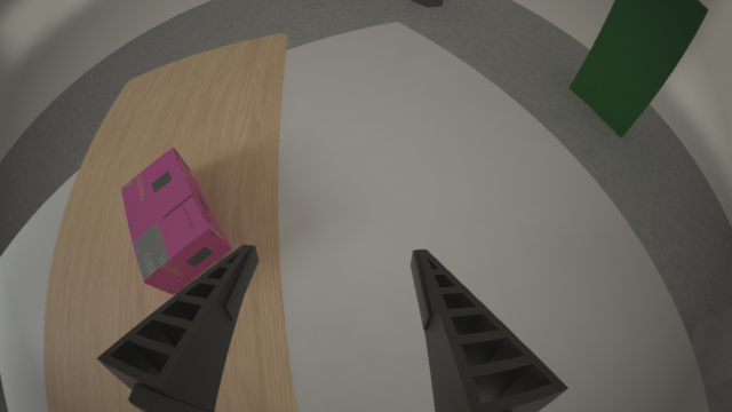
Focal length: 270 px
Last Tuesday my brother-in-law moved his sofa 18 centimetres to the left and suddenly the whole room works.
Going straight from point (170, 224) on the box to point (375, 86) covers 24.5 centimetres.
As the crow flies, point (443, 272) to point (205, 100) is 33 centimetres.
